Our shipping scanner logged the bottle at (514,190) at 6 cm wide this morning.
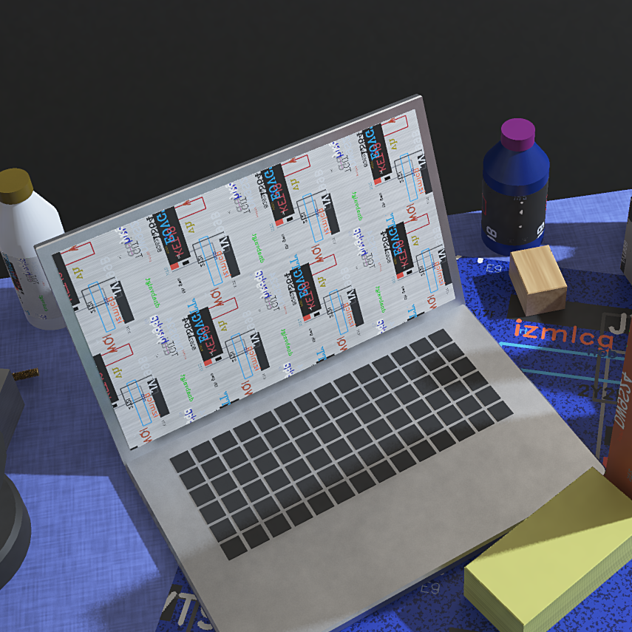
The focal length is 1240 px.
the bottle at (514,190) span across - 6 cm
